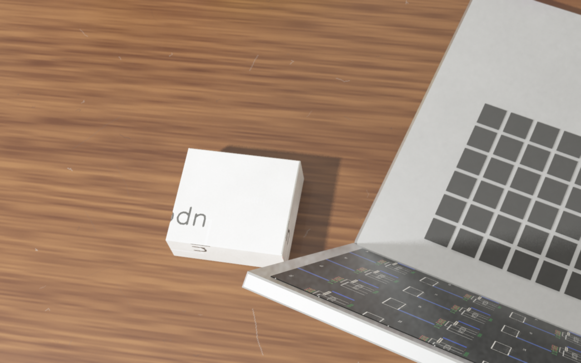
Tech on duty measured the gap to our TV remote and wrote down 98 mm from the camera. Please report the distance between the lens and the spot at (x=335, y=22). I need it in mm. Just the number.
751
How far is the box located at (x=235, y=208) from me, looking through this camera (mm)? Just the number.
659
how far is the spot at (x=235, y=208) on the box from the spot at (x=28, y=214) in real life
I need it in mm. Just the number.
157
